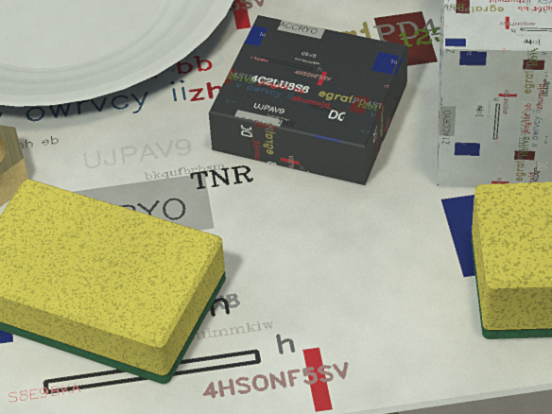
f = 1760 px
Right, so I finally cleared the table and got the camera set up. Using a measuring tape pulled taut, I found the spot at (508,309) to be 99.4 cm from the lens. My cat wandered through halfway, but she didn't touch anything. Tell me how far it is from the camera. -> It's 99.4 cm, as stated.
